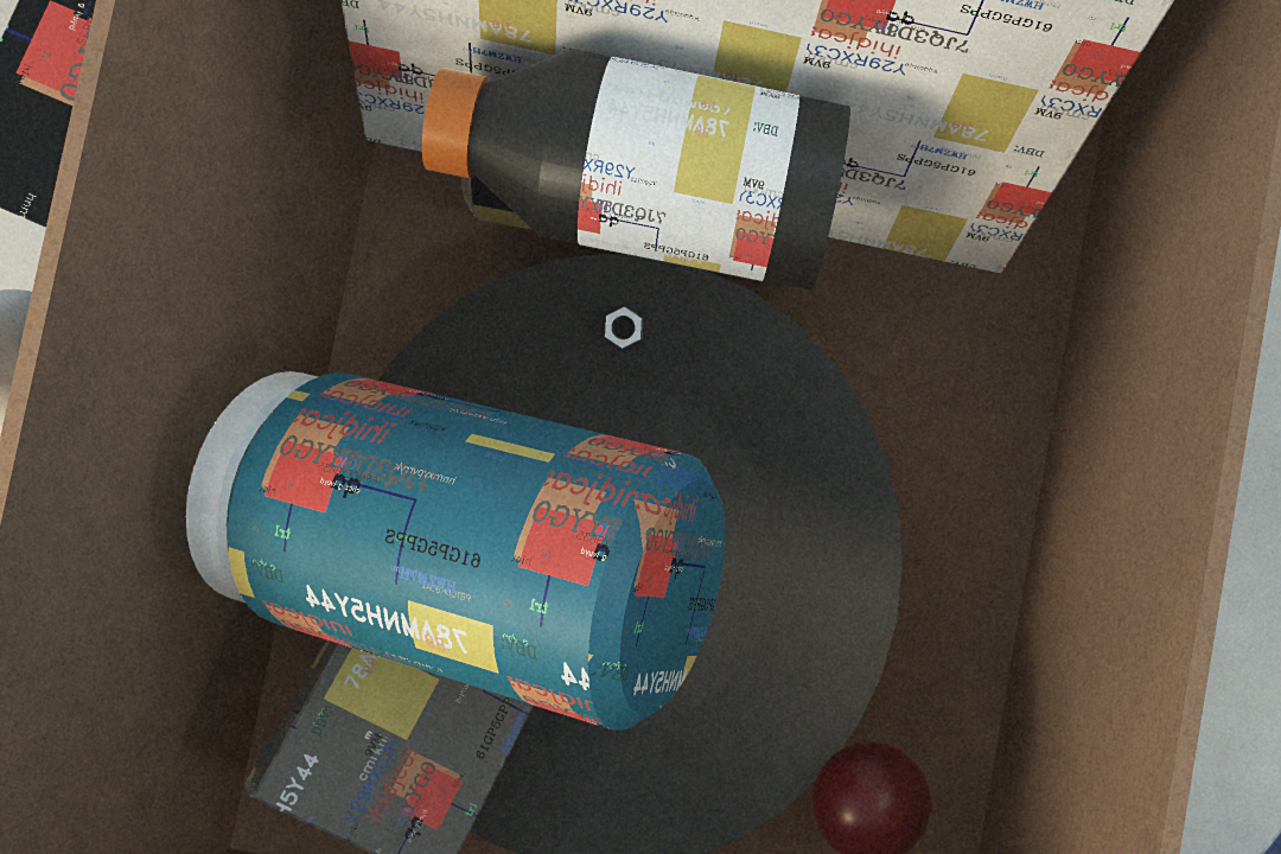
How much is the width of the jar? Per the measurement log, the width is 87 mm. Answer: 87 mm
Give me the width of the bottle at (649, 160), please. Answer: 62 mm
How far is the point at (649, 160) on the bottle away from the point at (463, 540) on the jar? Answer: 133 mm
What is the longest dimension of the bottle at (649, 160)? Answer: 137 mm
